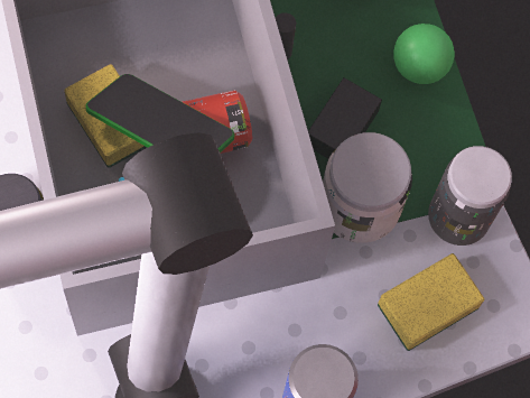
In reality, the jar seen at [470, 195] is 0.06 meters wide.
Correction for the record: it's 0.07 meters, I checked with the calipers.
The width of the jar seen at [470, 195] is 0.07 meters.
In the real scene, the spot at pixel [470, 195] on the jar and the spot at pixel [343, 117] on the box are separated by 0.21 meters, point to point.
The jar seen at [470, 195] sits 1.51 meters from the camera.
